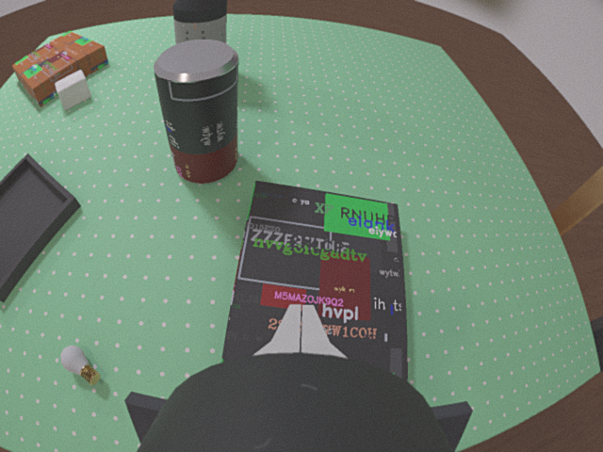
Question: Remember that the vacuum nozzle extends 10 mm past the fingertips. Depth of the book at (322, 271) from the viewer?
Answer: Roughly 228 mm

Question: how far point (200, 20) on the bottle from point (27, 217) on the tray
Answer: Roughly 287 mm

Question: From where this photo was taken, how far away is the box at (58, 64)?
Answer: Roughly 316 mm

